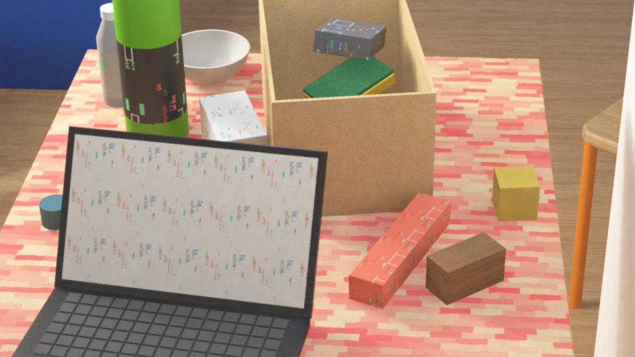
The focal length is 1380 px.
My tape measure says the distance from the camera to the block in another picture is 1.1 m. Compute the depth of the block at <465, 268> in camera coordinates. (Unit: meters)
1.59 m

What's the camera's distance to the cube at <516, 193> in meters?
1.72 m

